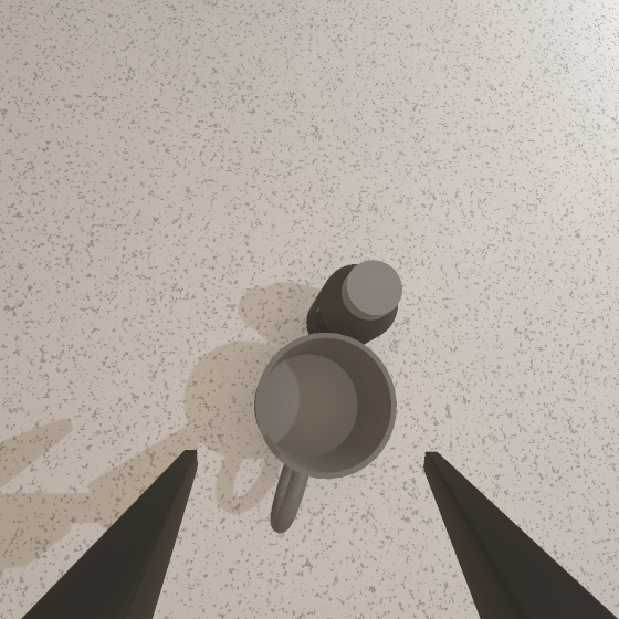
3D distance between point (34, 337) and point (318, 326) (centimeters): 19.3
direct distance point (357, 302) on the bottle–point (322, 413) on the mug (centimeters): 11.3
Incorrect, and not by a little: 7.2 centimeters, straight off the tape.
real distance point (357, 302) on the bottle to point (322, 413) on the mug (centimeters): 7.2
